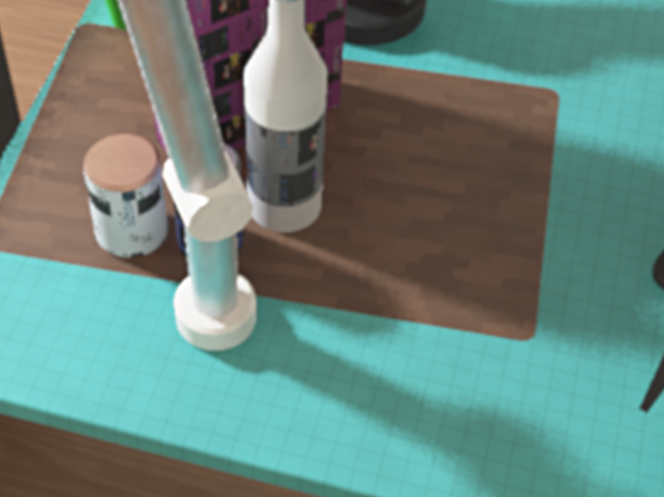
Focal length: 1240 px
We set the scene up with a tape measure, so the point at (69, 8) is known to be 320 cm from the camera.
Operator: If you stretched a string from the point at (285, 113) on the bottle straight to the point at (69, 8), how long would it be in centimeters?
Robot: 204.9 cm
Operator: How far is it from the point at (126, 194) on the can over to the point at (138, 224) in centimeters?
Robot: 5.4 cm
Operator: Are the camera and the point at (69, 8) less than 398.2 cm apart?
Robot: yes
